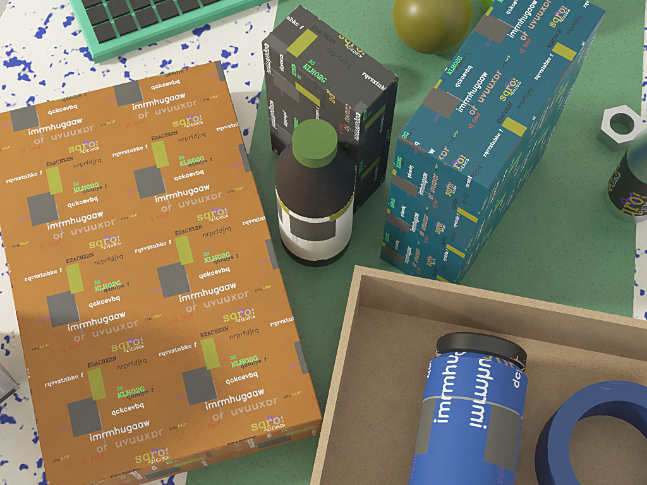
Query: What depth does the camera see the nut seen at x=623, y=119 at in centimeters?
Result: 88
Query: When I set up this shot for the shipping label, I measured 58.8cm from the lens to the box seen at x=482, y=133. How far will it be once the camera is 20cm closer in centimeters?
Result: 38.8
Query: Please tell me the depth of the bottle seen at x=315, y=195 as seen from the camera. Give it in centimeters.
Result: 65.8
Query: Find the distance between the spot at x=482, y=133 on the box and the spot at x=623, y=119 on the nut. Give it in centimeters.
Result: 25.6
